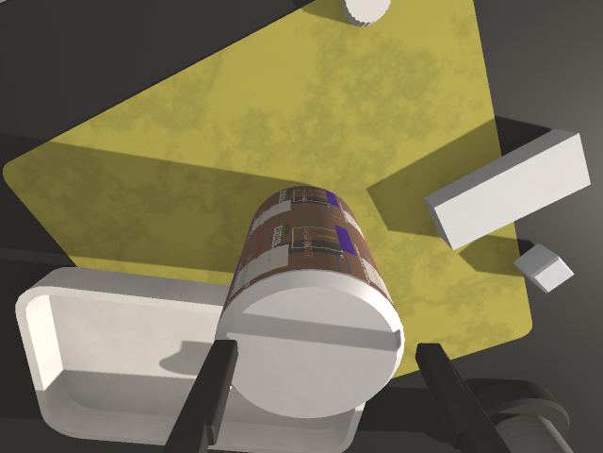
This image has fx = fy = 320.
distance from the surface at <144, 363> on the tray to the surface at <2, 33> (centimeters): 23.8
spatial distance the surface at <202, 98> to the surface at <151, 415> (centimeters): 27.8
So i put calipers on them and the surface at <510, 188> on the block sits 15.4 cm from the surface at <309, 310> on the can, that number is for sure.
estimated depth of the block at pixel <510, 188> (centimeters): 18.9
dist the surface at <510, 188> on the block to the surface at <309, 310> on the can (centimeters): 15.4
